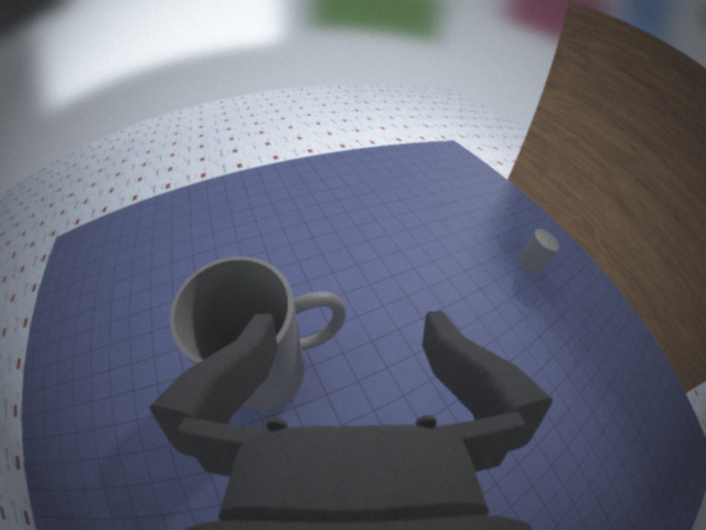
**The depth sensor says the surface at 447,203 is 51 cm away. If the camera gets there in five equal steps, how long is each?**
10.2 cm

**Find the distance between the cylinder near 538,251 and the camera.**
38.1 cm

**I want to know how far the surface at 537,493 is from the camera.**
19.3 cm

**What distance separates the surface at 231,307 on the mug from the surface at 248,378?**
14.6 cm

